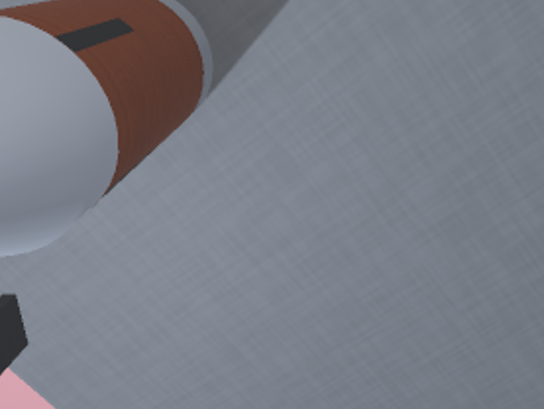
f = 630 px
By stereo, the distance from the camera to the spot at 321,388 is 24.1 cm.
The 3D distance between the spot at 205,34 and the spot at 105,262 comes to 8.9 cm.
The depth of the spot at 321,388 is 24.1 cm.
